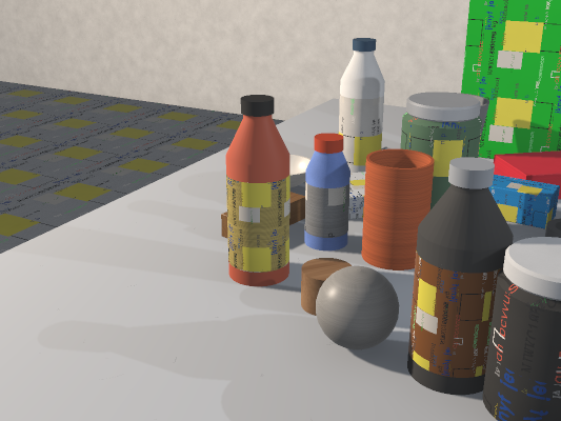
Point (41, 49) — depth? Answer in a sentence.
Measured from the camera, point (41, 49) is 171 inches away.
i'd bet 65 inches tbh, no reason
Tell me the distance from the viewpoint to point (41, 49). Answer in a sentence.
The depth of point (41, 49) is 171 inches.
